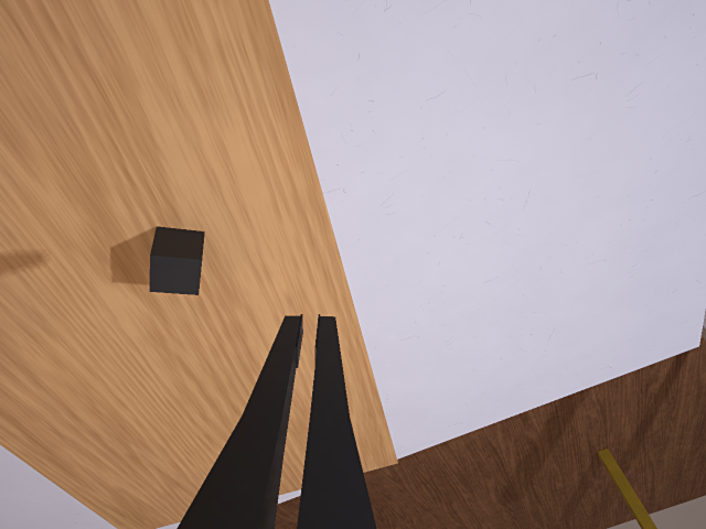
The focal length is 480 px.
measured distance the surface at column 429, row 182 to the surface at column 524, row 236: 9.2 cm
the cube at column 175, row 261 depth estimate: 27.2 cm
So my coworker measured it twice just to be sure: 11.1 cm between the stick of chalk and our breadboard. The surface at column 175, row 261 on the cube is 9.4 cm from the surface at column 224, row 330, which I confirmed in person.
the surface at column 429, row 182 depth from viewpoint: 30.1 cm
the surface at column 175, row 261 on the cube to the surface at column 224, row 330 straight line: 9.4 cm
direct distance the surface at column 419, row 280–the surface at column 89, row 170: 22.1 cm
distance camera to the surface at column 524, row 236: 34.5 cm
